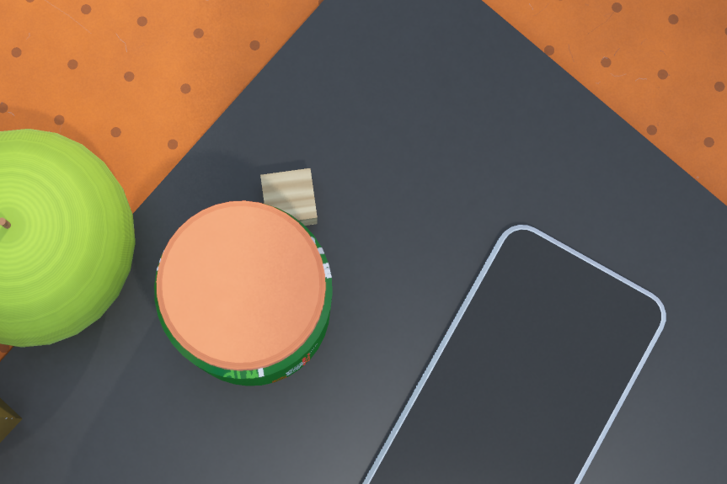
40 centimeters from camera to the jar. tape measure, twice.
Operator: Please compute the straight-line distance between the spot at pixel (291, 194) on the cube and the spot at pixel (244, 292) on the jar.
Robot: Straight line: 6.7 centimeters.
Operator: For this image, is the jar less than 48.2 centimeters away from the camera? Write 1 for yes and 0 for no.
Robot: 1
